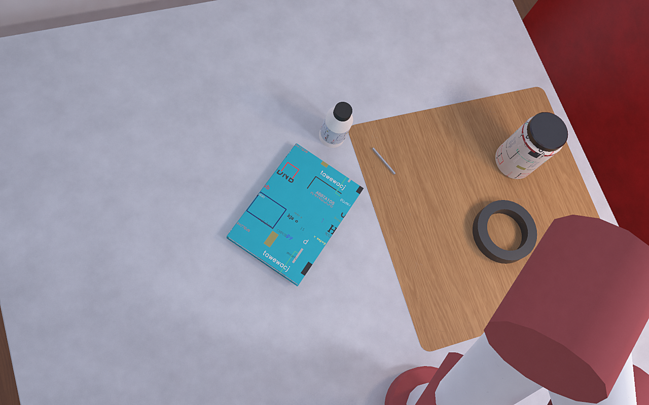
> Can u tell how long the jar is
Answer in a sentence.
It measures roughly 14.5 cm.
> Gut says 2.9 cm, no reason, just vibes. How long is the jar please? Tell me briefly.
Roughly 14.5 cm.
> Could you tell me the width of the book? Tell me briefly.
The book: about 14 cm.
